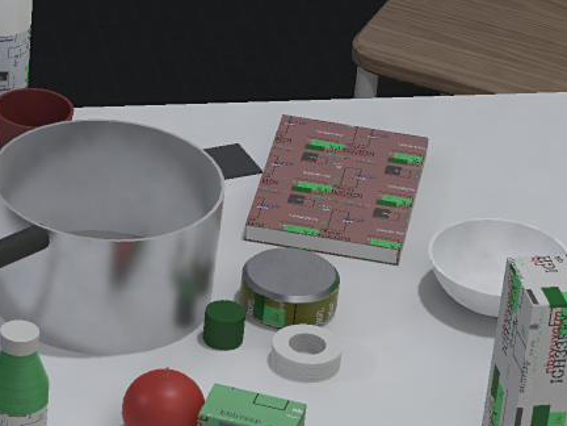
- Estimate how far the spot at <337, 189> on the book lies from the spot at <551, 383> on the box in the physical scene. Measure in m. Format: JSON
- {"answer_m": 0.49}
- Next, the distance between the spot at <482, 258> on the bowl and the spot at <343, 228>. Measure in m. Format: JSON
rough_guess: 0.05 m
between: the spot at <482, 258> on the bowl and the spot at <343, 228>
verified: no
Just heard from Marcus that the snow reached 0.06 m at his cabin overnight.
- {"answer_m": 0.13}
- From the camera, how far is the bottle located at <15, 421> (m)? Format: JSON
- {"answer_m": 2.47}
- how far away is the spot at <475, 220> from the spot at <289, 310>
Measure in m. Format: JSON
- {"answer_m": 0.22}
